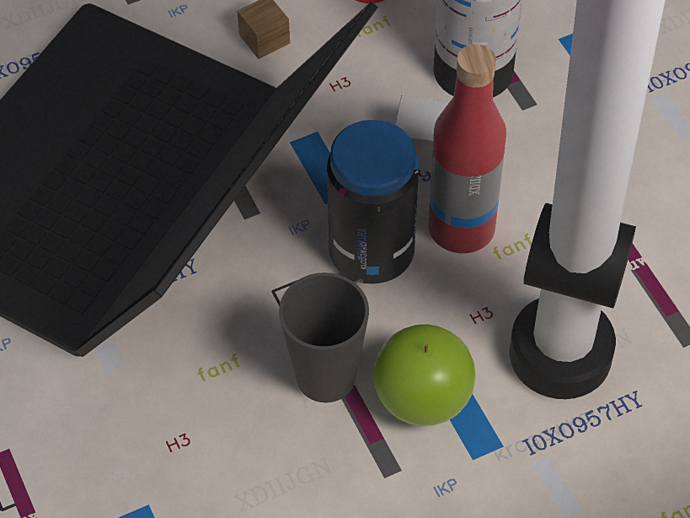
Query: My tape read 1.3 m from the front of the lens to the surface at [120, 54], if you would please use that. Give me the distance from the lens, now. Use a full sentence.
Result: Along the camera's viewing axis, the surface at [120, 54] is 1.3 m out.
